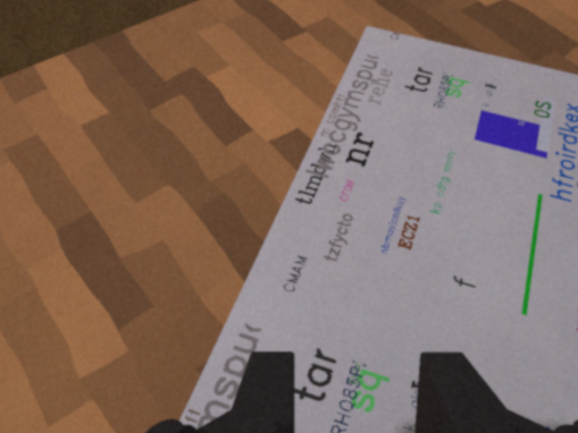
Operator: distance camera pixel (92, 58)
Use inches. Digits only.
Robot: 10.7
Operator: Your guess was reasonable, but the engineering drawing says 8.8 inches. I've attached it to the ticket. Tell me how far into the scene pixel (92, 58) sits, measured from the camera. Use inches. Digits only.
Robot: 8.8
